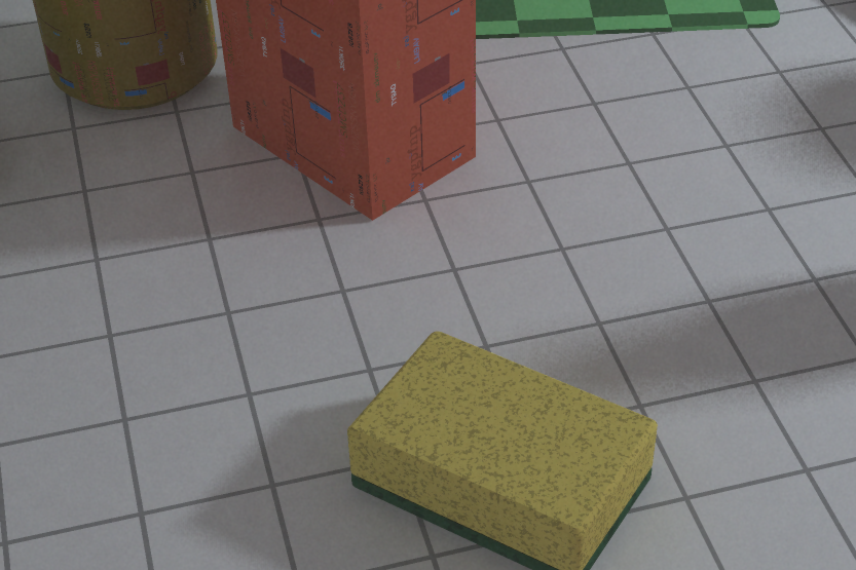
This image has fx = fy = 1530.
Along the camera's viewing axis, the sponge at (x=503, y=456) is 0.527 m out.
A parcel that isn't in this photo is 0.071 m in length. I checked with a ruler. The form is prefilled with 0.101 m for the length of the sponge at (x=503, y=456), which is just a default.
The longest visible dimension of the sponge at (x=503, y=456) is 0.098 m.
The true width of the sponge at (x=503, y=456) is 0.065 m.
